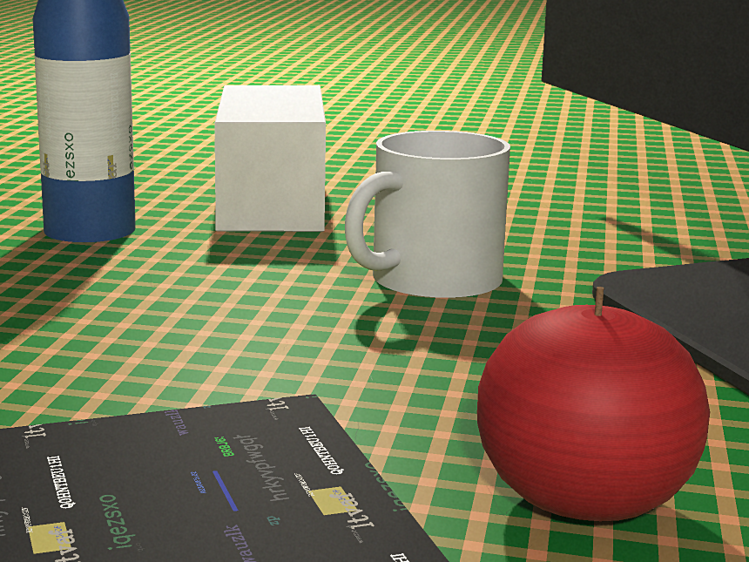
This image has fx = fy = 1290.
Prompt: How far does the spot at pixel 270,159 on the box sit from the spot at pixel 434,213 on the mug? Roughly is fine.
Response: approx. 0.15 m

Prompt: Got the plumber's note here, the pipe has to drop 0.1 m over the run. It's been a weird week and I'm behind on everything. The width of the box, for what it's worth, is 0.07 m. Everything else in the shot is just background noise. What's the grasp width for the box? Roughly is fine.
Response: 0.07 m

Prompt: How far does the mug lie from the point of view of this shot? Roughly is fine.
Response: approx. 0.7 m

